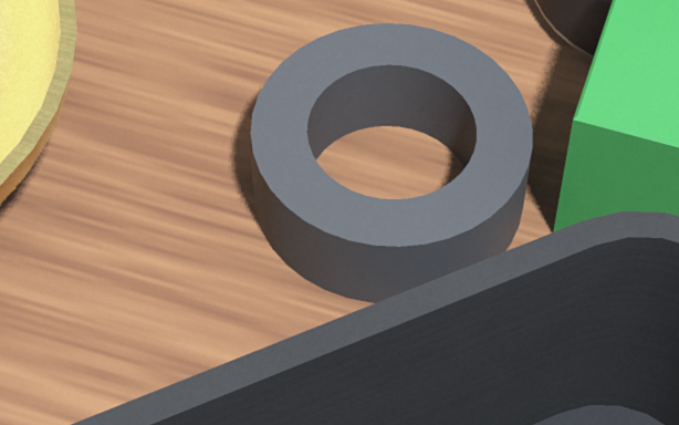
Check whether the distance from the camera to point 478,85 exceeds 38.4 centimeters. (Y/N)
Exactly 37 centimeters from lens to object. N
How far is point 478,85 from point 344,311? approximately 4.8 centimeters
